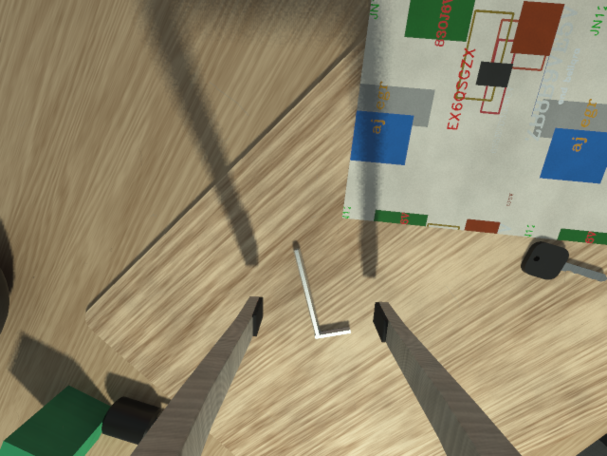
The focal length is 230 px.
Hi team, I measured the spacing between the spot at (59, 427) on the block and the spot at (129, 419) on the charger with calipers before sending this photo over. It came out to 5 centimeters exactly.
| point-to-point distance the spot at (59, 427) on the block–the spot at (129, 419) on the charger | 5 centimeters. |
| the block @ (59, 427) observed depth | 17.8 centimeters. |
